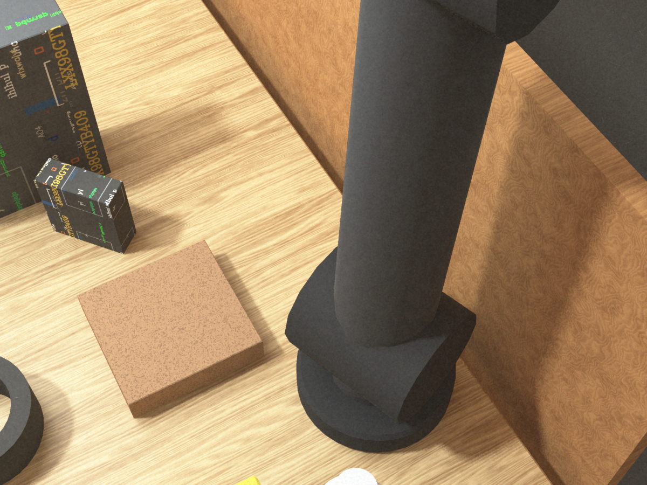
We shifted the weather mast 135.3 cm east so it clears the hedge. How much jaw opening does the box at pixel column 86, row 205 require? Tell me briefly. Edge to edge, the box at pixel column 86, row 205 spans 9.5 cm.
